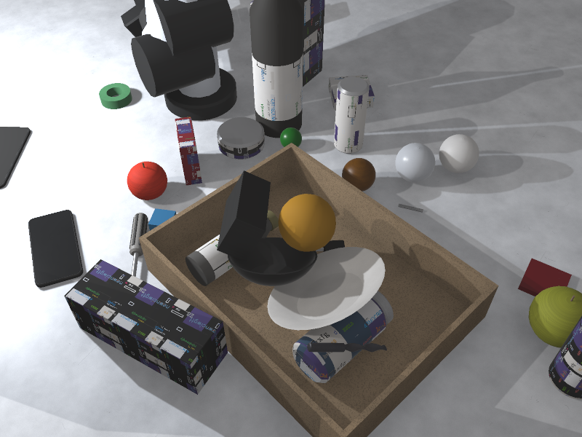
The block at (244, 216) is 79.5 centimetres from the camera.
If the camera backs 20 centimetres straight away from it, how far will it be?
99.5 centimetres.

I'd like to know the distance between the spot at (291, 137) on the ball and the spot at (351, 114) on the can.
11.6 centimetres.

